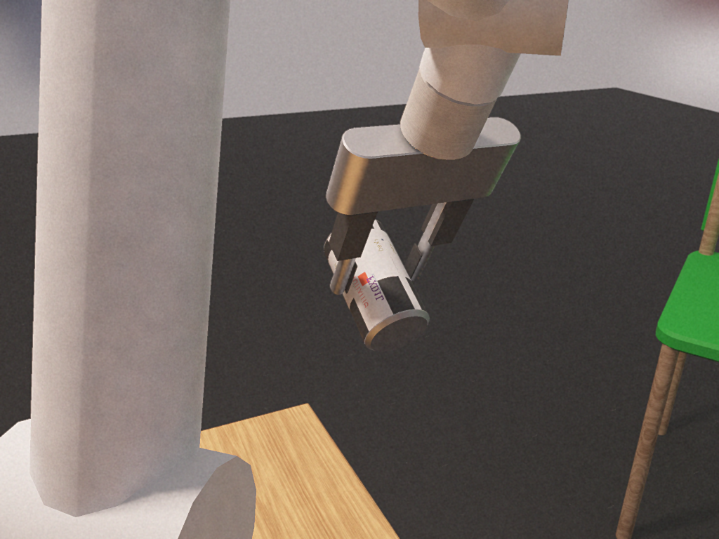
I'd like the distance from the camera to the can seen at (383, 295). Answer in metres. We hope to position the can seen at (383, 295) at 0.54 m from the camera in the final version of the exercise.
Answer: Approximately 0.632 m.
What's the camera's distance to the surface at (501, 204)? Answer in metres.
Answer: Approximately 3.035 m.
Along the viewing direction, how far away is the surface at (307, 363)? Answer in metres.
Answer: Approximately 1.85 m.
